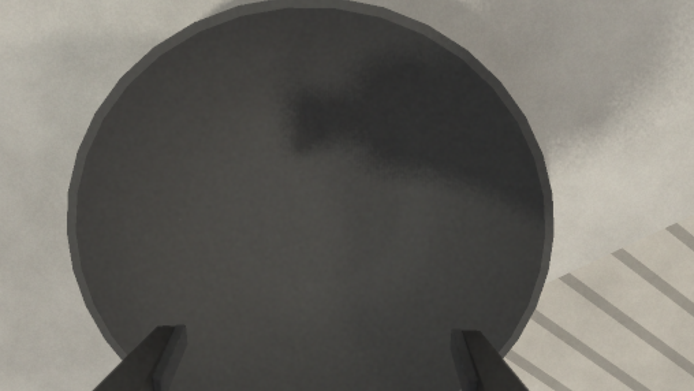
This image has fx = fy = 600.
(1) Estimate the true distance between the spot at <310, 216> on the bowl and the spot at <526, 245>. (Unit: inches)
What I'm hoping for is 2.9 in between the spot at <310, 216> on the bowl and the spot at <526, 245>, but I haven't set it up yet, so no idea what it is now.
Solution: 3.3 in
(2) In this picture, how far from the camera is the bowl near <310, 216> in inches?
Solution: 9.6 in
